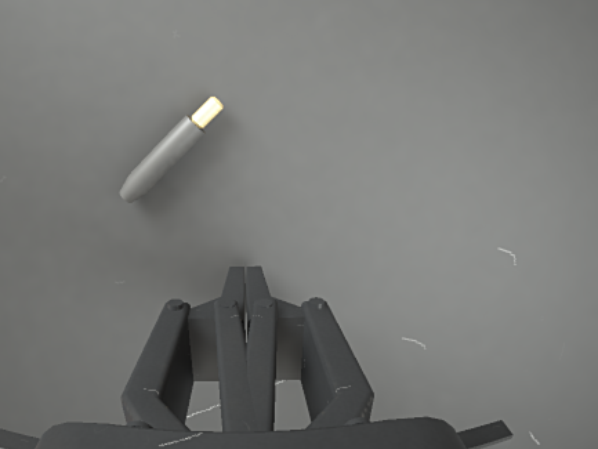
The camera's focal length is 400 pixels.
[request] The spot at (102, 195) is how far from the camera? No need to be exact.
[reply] I'd estimate 5 inches.
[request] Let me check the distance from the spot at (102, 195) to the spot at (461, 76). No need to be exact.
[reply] Close to 6 inches.
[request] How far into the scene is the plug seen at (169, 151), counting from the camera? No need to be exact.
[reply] 5 inches.
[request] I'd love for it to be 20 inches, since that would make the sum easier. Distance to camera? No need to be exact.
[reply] 5 inches or so.
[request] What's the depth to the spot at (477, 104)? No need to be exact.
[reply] The spot at (477, 104) sits about 6 inches away.
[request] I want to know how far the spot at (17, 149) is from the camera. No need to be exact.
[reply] 5 inches from the camera.
